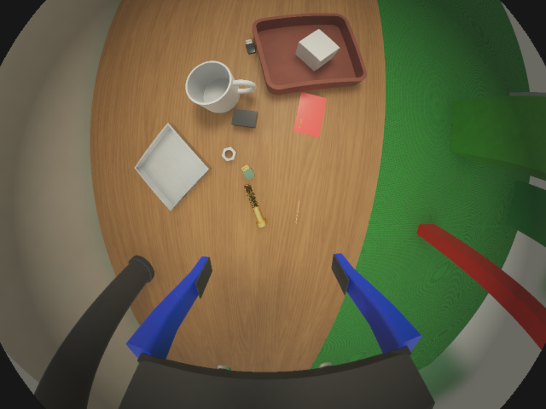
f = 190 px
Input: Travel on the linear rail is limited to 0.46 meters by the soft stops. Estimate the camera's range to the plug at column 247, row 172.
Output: About 0.372 meters
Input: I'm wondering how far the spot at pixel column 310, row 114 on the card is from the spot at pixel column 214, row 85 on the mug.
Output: About 0.204 meters
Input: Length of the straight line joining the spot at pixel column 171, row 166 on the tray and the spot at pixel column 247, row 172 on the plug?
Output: About 0.173 meters
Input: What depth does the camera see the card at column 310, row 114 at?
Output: About 0.347 meters
